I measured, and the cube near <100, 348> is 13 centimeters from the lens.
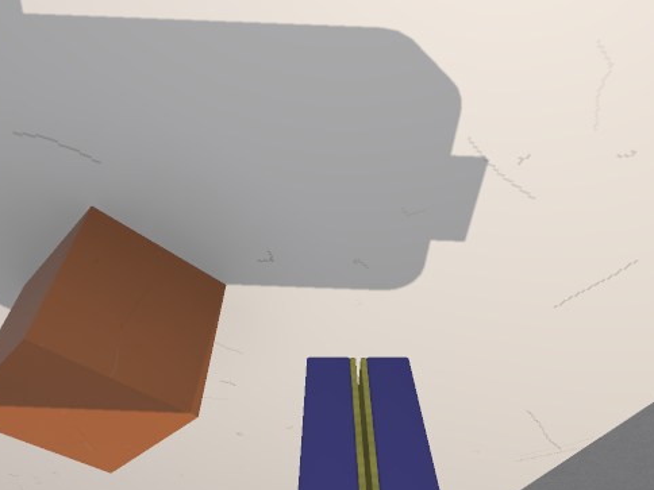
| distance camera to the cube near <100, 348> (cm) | 13 |
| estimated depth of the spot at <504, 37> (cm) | 11.7 |
